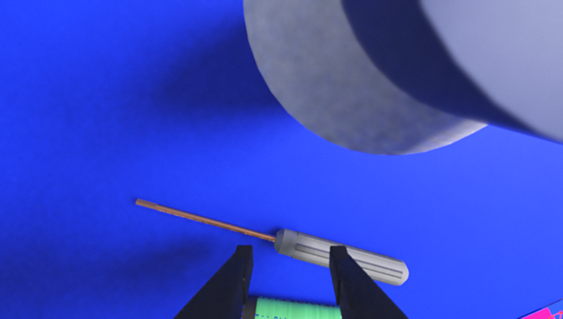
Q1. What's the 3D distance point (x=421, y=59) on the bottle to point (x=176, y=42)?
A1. Approximately 13.5 cm

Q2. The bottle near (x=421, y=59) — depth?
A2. Approximately 1.6 cm

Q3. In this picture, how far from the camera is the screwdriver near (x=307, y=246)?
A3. Approximately 14.5 cm

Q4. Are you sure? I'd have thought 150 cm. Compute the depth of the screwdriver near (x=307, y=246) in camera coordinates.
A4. Approximately 14.5 cm

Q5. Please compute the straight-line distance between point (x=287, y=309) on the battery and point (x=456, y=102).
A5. Approximately 16.1 cm

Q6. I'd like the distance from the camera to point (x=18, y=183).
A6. Approximately 15.3 cm

